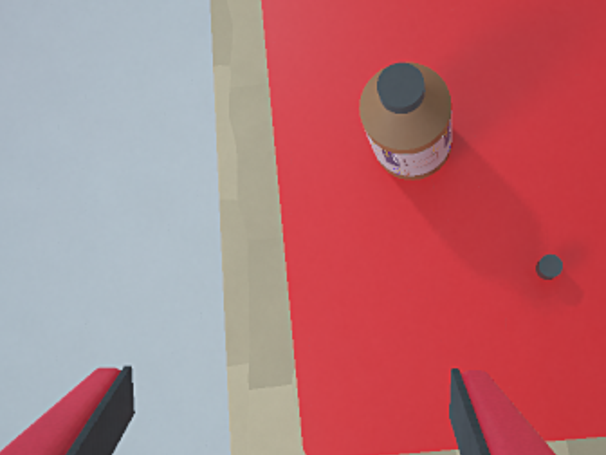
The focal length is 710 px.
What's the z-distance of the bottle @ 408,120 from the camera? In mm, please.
~457 millimeters
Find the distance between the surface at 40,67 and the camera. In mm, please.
~1397 millimeters
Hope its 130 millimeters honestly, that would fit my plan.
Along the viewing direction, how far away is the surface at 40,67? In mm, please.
~1397 millimeters
